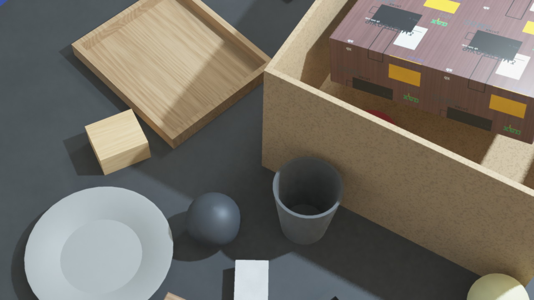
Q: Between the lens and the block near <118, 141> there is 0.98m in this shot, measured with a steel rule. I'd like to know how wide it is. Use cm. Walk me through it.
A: Distance: about 98.0 cm (given)
Opposite edges: (93, 151), (142, 131)
Size in the image = sqrt((142 - 93)^2 + (151 - 131)^2) = 53 px
Focal length: about 780 px
Actual size = distance * size in the image / focal length = 98.0 * 53 / 780 = 6.7 cm
